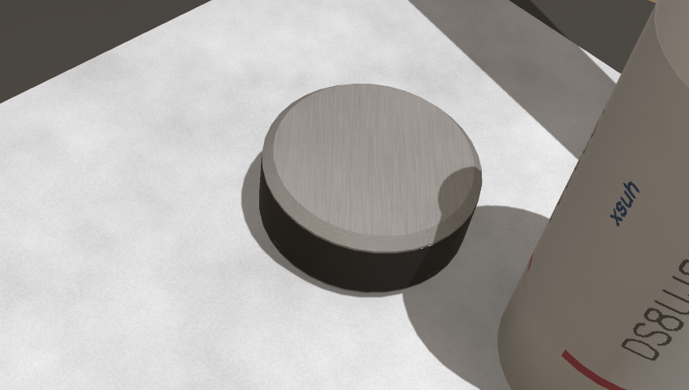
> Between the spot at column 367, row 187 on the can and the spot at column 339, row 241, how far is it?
Approximately 1 inch.
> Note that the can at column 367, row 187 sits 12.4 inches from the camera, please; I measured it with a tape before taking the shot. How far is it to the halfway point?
6.2 inches.
